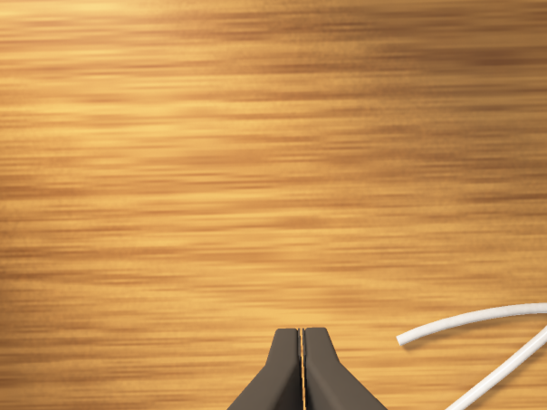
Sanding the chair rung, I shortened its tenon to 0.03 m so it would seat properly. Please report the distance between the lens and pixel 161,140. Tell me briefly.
Approximately 0.235 m.
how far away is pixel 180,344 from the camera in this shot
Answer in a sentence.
That's 0.252 m.
